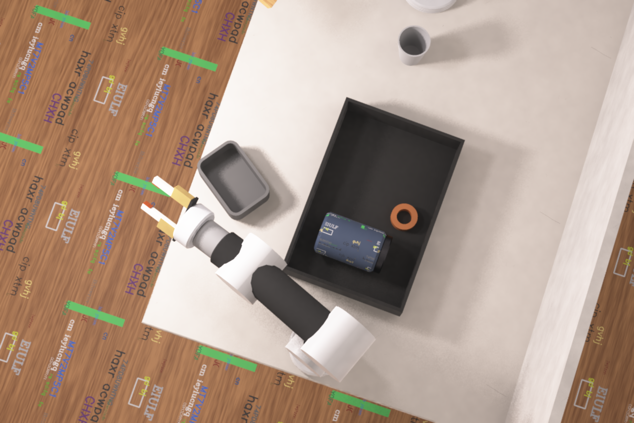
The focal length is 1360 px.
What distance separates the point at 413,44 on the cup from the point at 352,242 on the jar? Approximately 47 cm
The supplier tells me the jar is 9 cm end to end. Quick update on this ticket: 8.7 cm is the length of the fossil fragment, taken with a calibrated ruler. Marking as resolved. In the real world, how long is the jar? 9 cm
